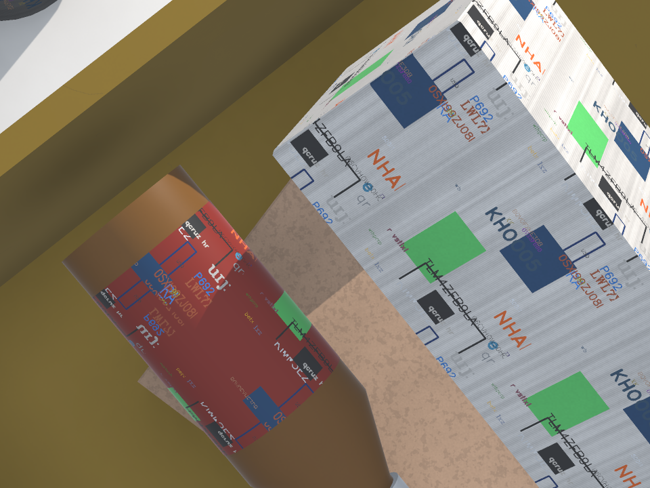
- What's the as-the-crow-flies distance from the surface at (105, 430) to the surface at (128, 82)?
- 0.153 meters
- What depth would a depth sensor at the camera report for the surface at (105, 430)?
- 0.519 meters
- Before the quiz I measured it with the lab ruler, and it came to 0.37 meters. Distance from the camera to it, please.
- 0.37 meters
